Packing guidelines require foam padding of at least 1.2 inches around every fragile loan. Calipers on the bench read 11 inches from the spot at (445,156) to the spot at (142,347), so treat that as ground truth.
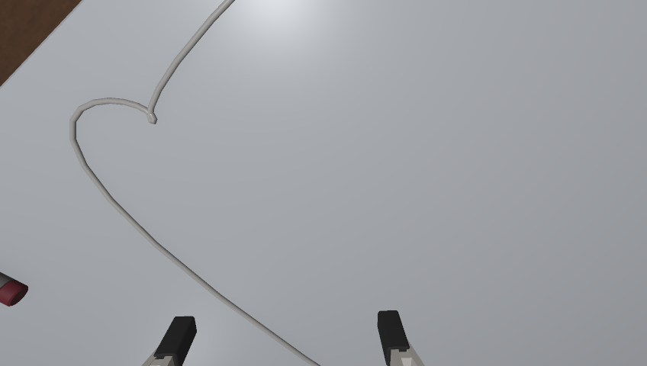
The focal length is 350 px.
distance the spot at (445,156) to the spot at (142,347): 11 inches.
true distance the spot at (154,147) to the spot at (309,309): 6 inches.
